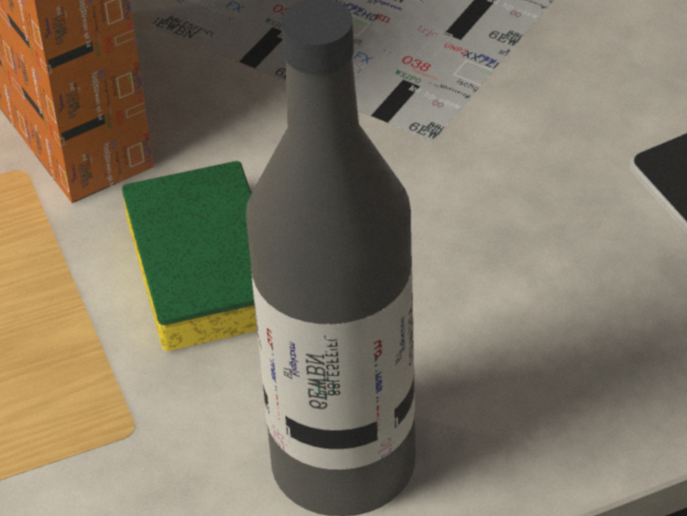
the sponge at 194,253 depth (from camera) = 118cm
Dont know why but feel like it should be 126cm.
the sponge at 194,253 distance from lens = 118cm
